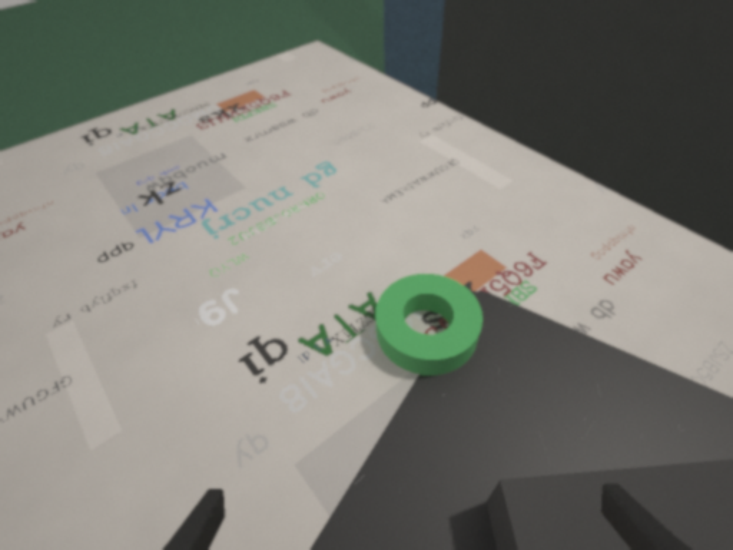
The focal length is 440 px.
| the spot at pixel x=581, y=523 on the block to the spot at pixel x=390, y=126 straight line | 38 cm. |
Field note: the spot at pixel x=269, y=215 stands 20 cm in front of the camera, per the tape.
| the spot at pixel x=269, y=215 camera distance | 20 cm. |
